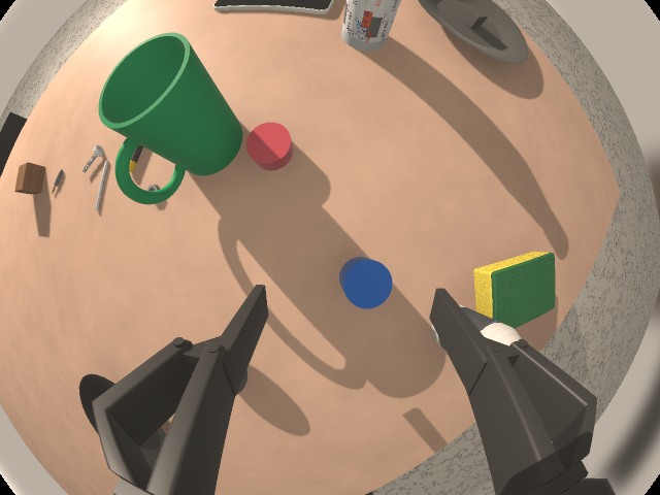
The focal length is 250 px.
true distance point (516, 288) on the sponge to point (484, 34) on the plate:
33.8 centimeters.
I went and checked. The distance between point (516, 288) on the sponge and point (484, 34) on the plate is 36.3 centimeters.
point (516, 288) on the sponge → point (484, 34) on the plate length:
36.3 centimeters.
